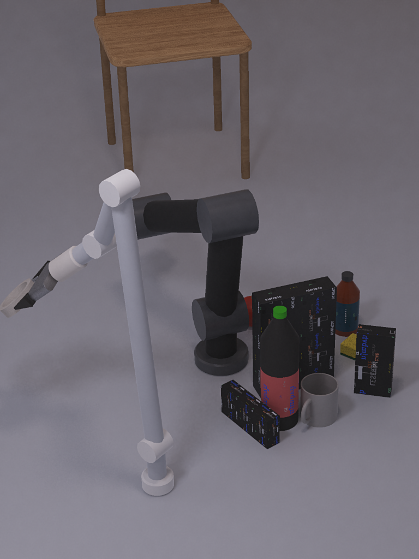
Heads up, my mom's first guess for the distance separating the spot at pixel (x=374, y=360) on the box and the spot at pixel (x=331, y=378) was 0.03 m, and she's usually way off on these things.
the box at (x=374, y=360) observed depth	2.75 m
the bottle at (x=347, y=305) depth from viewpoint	2.97 m
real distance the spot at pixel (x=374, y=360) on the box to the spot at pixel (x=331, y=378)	0.11 m
